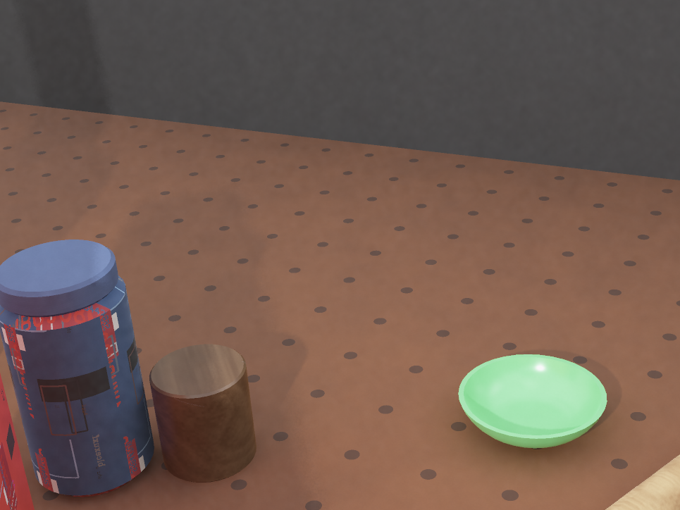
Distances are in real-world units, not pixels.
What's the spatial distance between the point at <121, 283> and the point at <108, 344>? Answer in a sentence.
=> The point at <121, 283> and the point at <108, 344> are 36 millimeters apart.
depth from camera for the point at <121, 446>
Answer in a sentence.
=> The point at <121, 446> sits 581 millimeters from the camera.
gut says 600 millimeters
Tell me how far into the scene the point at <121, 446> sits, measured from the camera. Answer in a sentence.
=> The range from the camera to the point at <121, 446> is 581 millimeters.
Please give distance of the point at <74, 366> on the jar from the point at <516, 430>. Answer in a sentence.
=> The distance from the point at <74, 366> on the jar to the point at <516, 430> is 255 millimeters.
